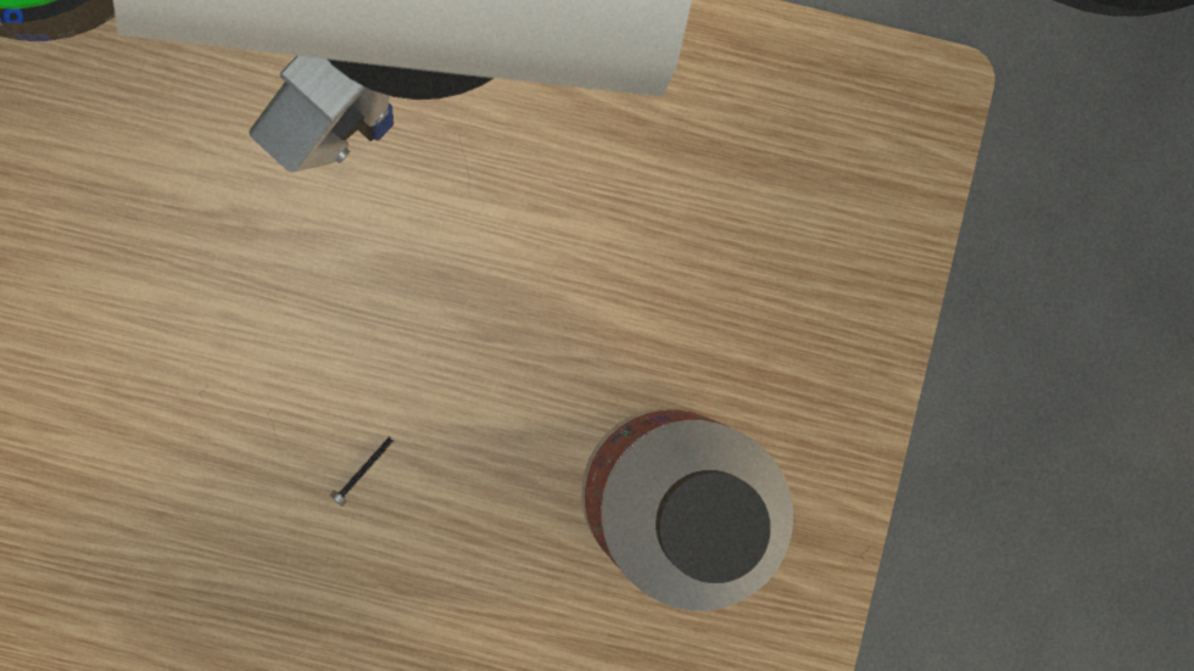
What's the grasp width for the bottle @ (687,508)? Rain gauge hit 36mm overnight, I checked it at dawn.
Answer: Approx. 52mm.
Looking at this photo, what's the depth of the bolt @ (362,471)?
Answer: Approx. 1010mm.
